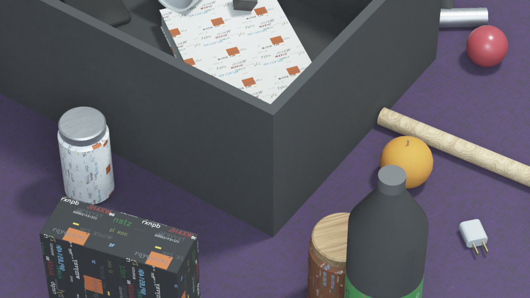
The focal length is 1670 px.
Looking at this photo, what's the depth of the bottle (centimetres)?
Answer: 178 cm
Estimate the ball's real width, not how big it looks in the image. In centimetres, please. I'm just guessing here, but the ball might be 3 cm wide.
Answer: 6 cm
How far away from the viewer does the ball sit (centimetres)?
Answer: 228 cm
